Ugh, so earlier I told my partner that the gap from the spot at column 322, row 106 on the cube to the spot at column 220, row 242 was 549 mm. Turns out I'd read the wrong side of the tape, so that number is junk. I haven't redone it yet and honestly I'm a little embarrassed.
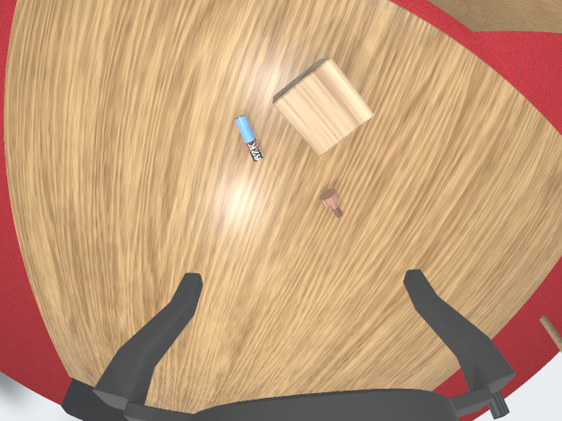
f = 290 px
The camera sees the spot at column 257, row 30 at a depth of 214 mm.
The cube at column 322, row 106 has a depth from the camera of 197 mm.
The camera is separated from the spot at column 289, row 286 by 354 mm.
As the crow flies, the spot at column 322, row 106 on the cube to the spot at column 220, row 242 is 193 mm.
